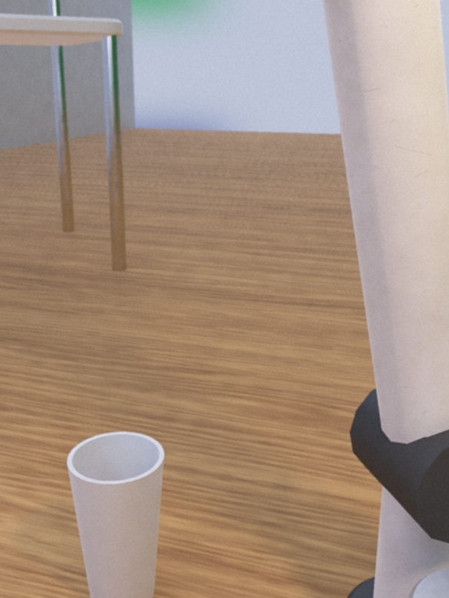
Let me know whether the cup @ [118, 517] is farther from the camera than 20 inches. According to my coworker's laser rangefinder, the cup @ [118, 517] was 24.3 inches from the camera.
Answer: yes
